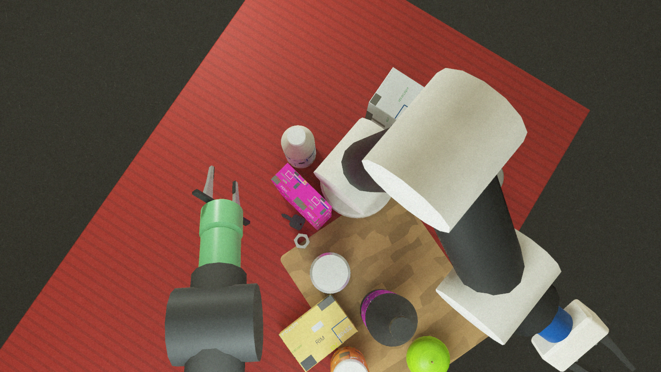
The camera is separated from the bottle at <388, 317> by 0.759 meters.
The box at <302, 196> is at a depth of 0.844 meters.
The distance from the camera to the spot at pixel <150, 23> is 1.944 meters.
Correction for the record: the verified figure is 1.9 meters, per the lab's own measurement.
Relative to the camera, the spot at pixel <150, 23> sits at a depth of 1.9 meters.
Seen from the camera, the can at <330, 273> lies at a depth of 0.874 meters.
